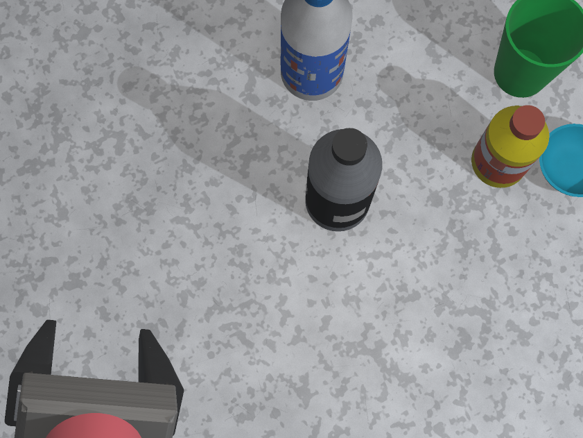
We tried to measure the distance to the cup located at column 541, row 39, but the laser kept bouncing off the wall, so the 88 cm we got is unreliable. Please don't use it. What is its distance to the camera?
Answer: around 98.2 cm
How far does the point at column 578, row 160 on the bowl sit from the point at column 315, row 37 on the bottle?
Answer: around 32.1 cm
